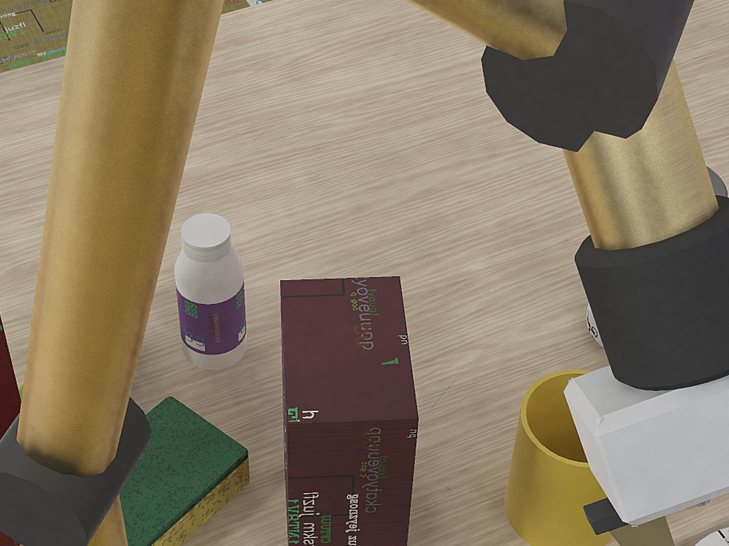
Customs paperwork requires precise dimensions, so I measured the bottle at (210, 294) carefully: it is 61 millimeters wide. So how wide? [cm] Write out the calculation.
Real size = 6.1 cm, as given
So the width is 6.1 cm.
